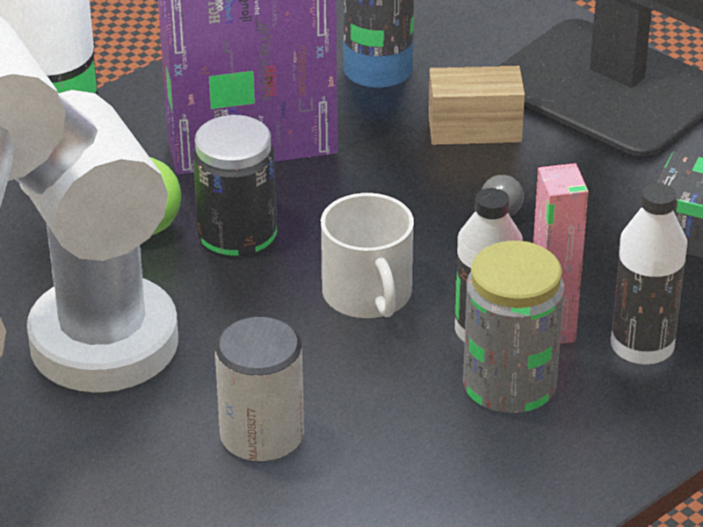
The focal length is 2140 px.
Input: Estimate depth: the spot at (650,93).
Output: Roughly 2.29 m
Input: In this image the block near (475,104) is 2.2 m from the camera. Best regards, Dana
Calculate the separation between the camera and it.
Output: 2.2 m
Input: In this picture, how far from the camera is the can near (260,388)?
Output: Roughly 1.81 m
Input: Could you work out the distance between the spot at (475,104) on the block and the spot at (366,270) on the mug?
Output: Roughly 0.3 m
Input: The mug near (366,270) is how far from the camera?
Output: Roughly 1.98 m
